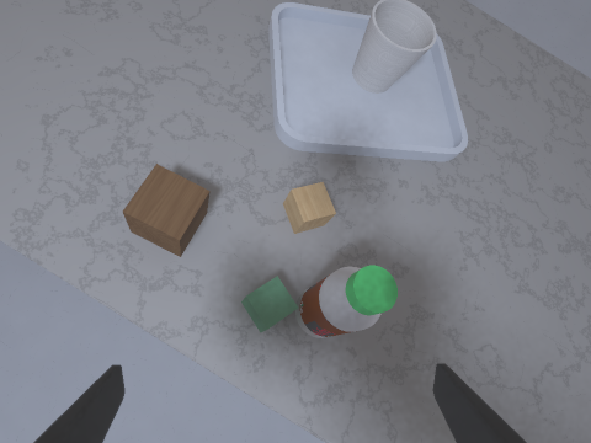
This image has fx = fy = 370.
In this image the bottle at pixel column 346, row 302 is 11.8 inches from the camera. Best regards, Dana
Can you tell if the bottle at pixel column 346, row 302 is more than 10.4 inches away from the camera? Yes.
